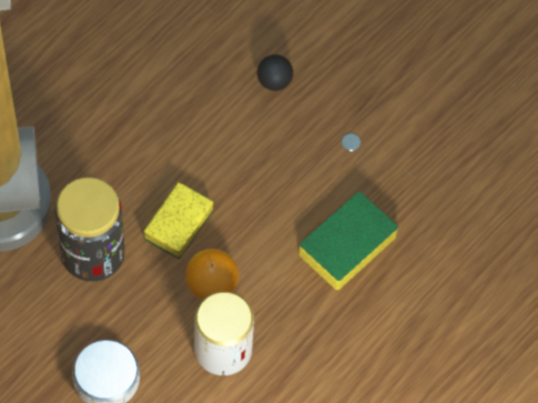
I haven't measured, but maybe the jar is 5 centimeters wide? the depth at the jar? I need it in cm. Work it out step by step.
True span ≈ 8.1 cm
Edges: (58, 232), (122, 227)
Apparent span = √((122 − 58)² + (232 − 227)²) = 64 px
Focal length ≈ 2090 px
Distance = focal length × true span / apparent span = 2090 × 8.1 / 64 = 264.5 cm
